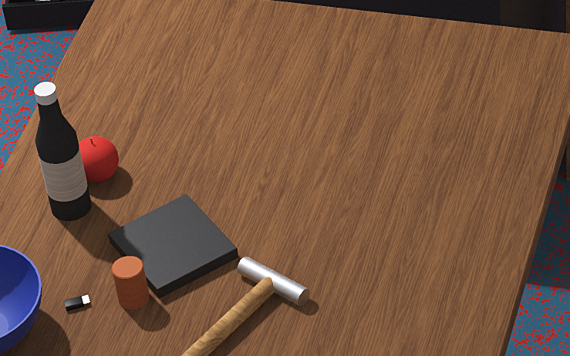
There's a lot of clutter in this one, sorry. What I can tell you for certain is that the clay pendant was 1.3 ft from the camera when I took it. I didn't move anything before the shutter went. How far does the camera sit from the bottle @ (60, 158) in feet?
Estimated at 10 ft.
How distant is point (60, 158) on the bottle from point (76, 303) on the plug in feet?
They're about 0.7 ft apart.
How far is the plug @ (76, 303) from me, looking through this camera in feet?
The plug @ (76, 303) sits about 9.9 ft away.
